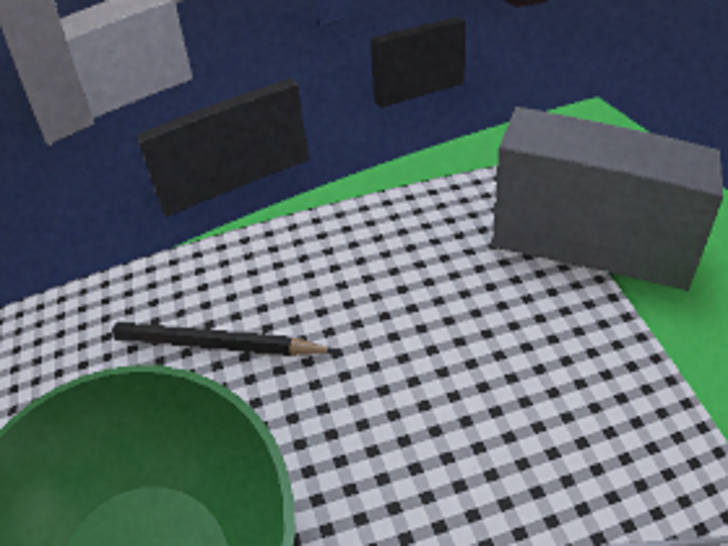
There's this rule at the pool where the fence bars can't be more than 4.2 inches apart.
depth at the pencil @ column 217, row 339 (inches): 10.3
